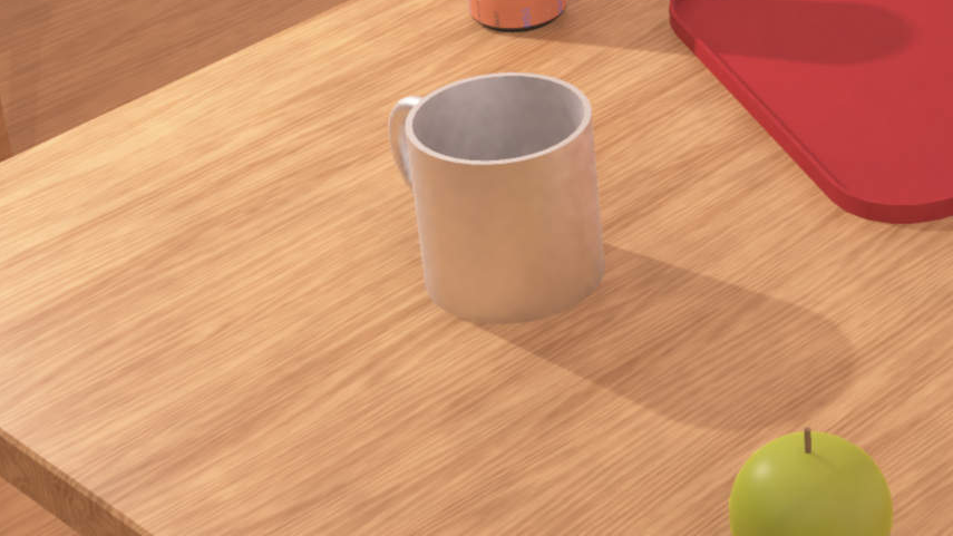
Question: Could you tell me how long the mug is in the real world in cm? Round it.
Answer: My estimate is 12 centimeters.

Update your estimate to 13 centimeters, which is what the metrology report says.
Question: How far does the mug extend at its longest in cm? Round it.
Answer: 13 centimeters end to end.

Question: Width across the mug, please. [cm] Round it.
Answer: 9 centimeters wide.

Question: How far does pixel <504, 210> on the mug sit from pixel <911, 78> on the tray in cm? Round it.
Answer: It comes to 32 centimeters.

